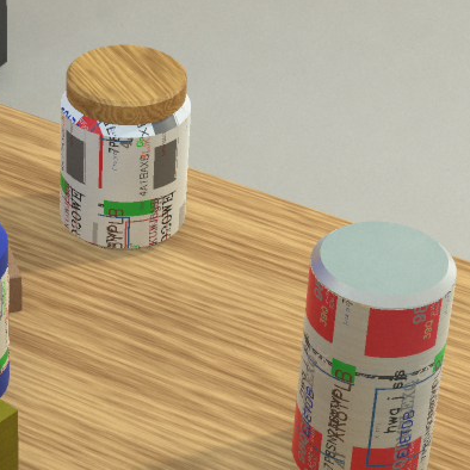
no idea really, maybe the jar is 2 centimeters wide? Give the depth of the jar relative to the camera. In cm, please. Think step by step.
Actual span ≈ 7.0 cm
Opposite edges: (61, 146), (188, 149)
Span in pixels = √((188 − 61)² + (149 − 146)²) = 127 px
Focal length ≈ 1880 px
Distance = focal length × actual span / span in pixels = 1880 × 7.0 / 127 = 103.6 cm
